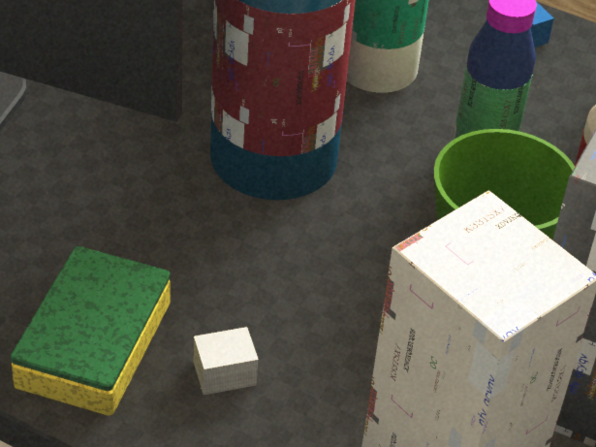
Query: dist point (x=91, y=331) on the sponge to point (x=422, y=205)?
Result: Around 256 mm.
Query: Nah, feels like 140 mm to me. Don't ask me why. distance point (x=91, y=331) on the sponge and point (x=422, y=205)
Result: approx 256 mm
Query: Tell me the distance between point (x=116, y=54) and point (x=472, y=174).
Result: The distance is about 239 mm.
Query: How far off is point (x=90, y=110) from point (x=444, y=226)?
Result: Just about 392 mm.
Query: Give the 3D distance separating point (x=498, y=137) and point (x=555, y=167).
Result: Estimated: 41 mm.
